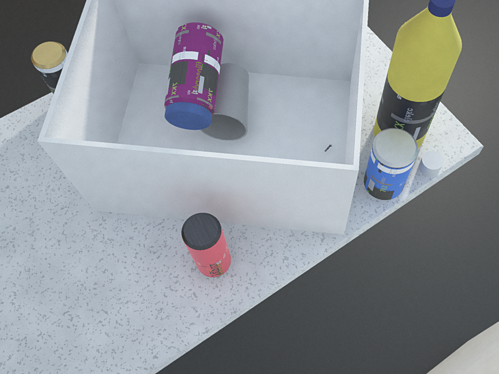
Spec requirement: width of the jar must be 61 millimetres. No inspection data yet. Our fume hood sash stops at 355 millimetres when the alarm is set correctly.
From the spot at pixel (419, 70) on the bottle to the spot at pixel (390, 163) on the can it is 136 millimetres.
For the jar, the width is 72 millimetres.
